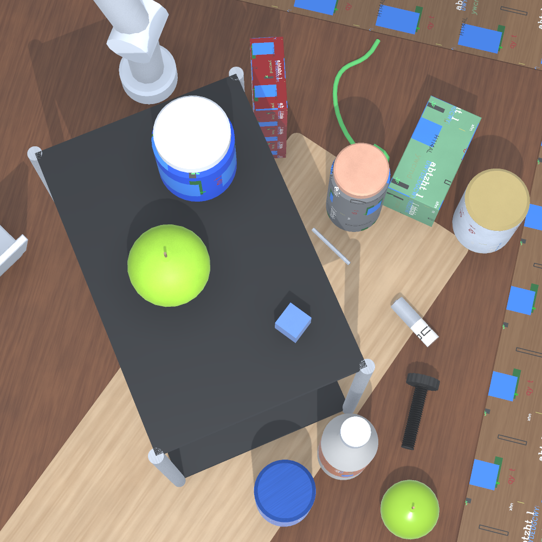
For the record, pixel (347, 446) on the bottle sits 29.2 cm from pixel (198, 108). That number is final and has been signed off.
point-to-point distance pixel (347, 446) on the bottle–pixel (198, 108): 29.2 cm
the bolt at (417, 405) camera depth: 115.2 cm
